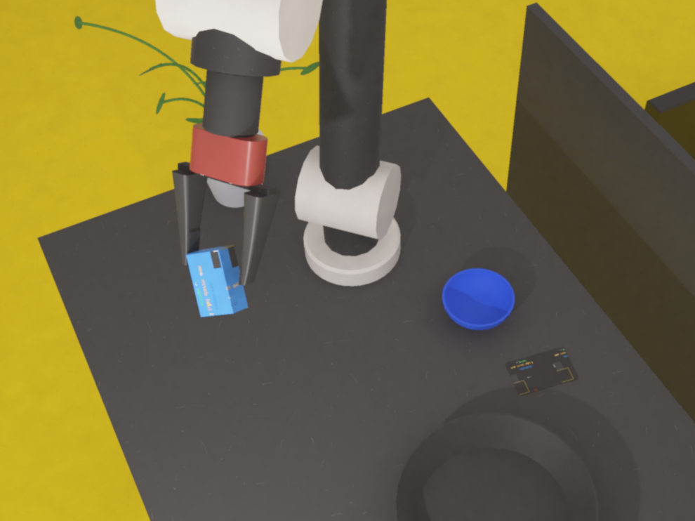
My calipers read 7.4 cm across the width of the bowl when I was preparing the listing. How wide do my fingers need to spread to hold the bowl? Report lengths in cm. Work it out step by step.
Real size ≈ 7.4 cm (from the question)
No estimate is needed, so the answer is 7.4 cm.
